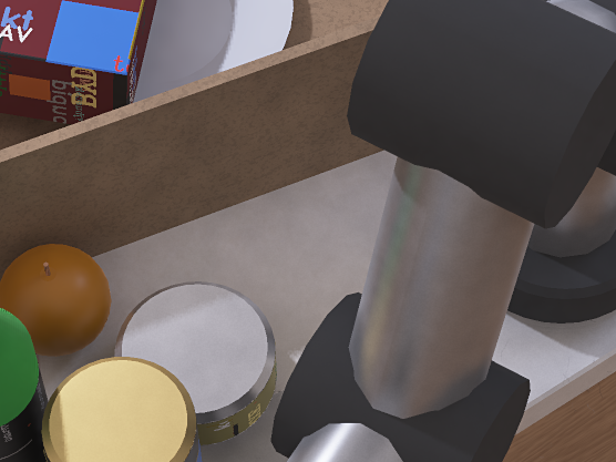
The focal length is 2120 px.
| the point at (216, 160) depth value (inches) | 45 |
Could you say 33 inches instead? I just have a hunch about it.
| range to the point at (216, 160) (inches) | 45 |
